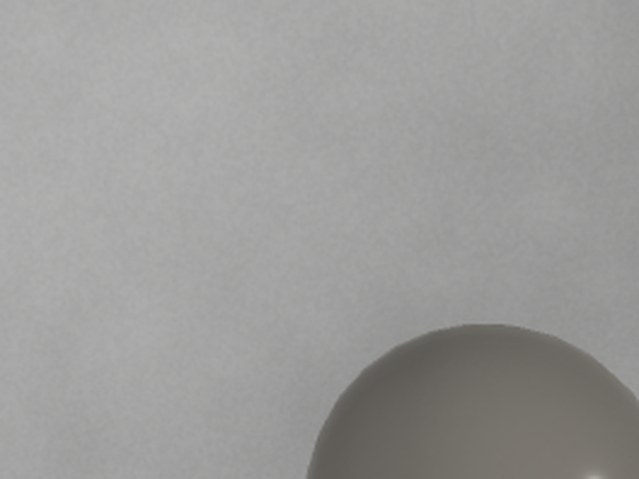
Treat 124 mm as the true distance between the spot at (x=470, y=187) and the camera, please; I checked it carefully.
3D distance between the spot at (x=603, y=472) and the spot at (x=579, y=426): 4 mm
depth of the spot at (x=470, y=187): 124 mm
